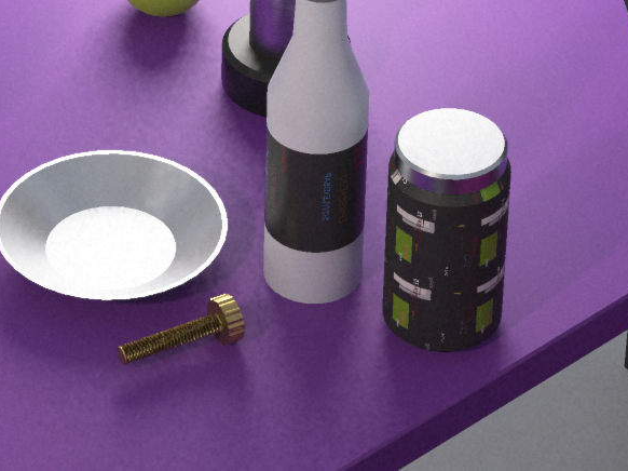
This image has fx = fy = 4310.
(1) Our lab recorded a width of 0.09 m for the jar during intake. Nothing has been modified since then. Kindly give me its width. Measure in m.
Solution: 0.09 m
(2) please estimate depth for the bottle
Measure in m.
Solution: 3.21 m
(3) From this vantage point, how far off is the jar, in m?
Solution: 3.18 m
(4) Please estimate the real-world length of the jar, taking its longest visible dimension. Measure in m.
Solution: 0.19 m
